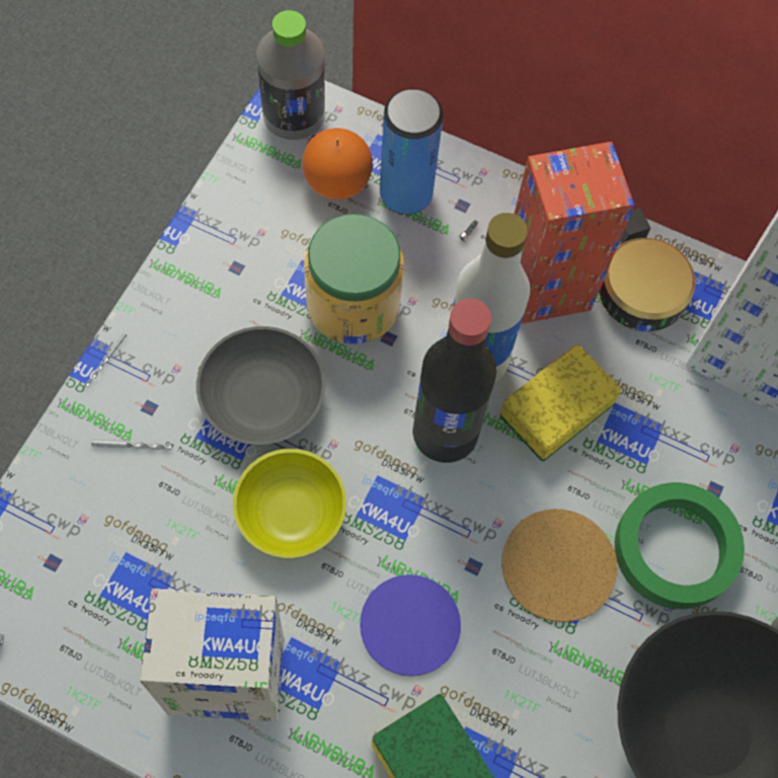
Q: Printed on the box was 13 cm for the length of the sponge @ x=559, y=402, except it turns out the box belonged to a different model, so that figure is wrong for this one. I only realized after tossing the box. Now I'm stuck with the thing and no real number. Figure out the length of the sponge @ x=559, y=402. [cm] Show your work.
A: Distance from the camera ≈ 110.4 cm
Edge pixels: (518, 435), (601, 368)
Apparent span = √((601 − 518)² + (435 − 368)²) = 107 px
Focal length ≈ 1240 px
Physical span = distance from the camera × apparent span / focal length = 110.4 × 107 / 1240 = 9.5 cm
